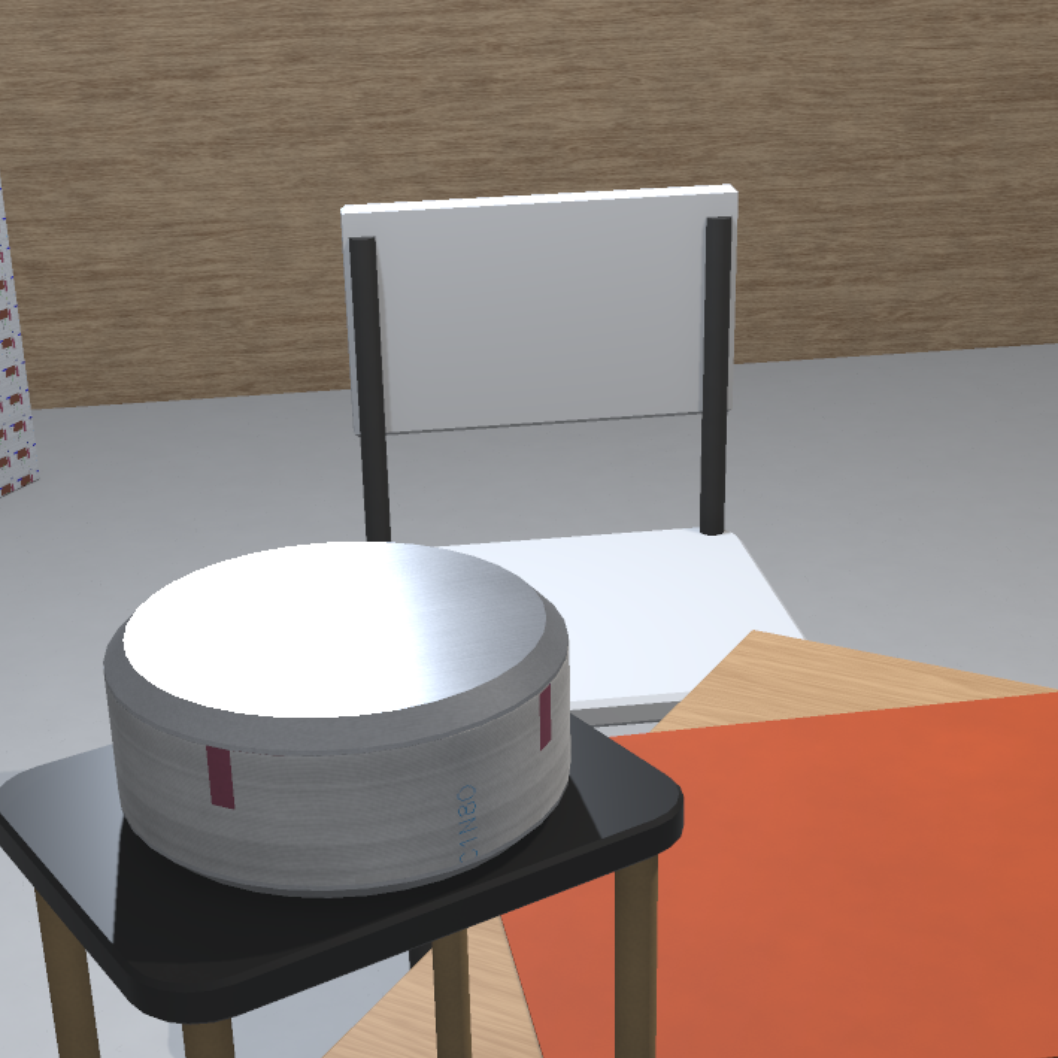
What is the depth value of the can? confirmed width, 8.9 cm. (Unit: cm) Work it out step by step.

True size = 8.9 cm (your figure)
Edge pixels: (109, 720), (569, 720)
Size in pixels = 569 - 109 = 460 px
Focal length ≈ 1940 px
Depth = focal length · true size / size in pixels = 1940 · 8.9 / 460 = 37.5 cm
